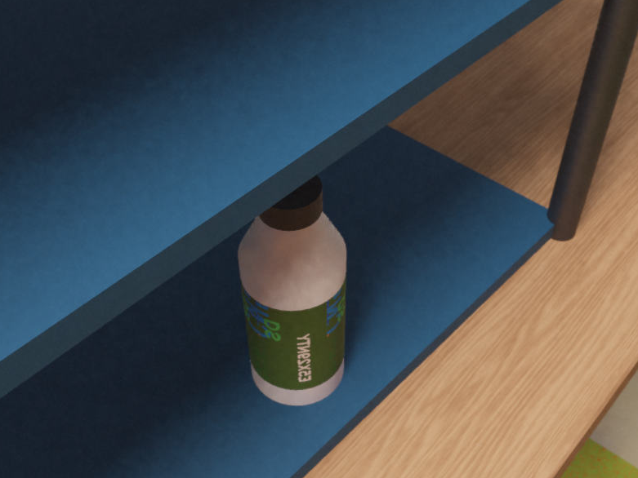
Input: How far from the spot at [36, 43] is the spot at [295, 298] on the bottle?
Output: 0.158 meters
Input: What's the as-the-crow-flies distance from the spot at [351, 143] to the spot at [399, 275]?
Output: 0.223 meters
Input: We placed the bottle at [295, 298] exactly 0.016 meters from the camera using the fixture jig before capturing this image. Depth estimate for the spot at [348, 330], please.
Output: 0.47 meters
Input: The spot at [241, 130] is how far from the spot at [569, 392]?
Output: 0.274 meters
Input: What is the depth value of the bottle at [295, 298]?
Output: That 0.016 meters doesn't fit this picture. I'd estimate 0.369 meters.
